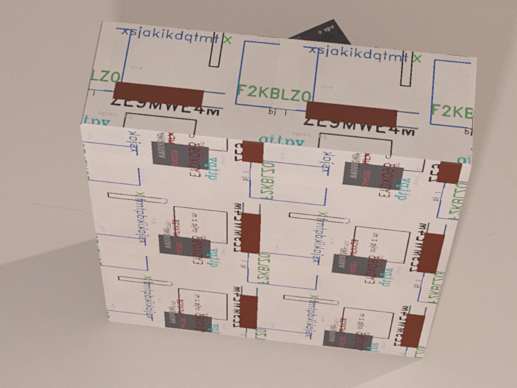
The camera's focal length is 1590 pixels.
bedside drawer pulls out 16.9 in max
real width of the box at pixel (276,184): 7 in
